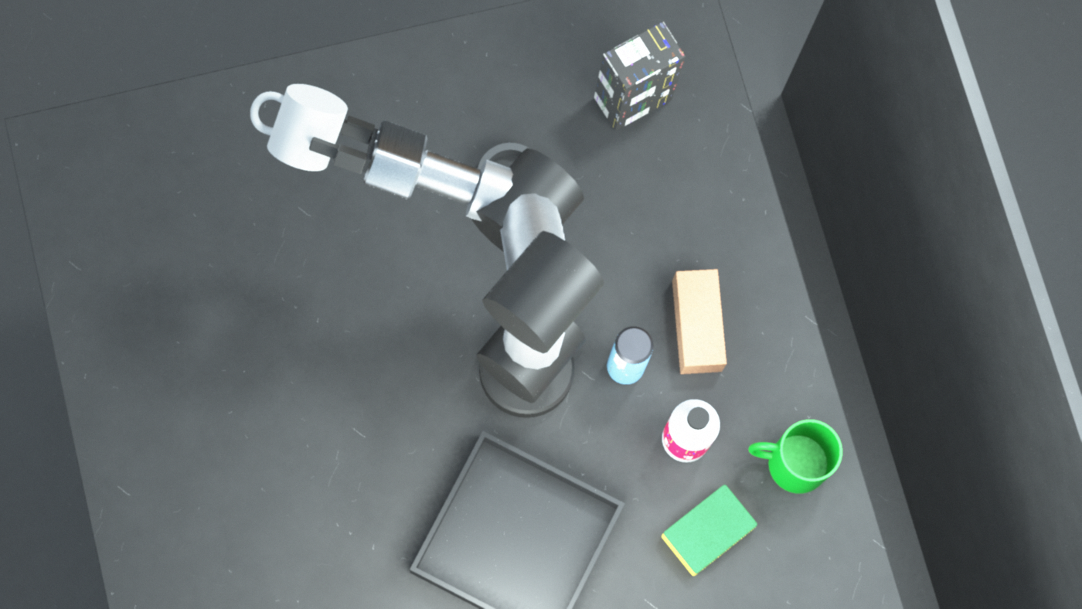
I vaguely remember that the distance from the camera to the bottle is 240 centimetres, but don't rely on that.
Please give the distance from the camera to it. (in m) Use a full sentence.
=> The depth at the bottle is 2.81 metres.
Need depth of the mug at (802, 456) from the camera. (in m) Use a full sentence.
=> The mug at (802, 456) has a depth from the camera of 2.93 metres.
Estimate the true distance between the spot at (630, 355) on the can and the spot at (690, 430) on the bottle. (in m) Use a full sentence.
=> A string stretched from the spot at (630, 355) on the can to the spot at (690, 430) on the bottle would measure 0.13 metres.
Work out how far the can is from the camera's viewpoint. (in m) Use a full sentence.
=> The distance from the camera to the can is 2.82 metres.
